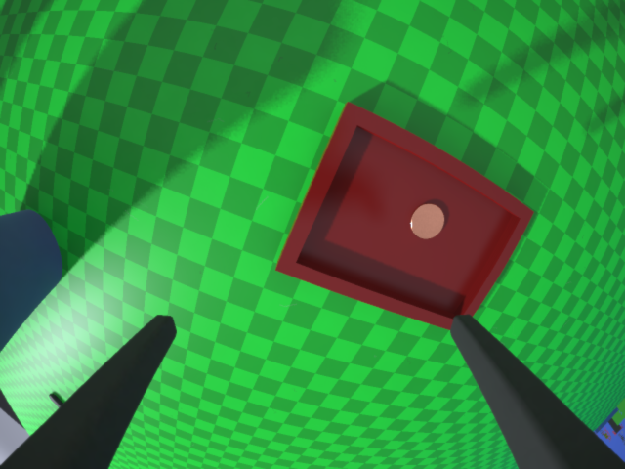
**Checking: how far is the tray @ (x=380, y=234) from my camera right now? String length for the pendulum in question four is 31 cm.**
14.3 cm.

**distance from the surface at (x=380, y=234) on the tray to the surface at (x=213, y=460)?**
29.7 cm.

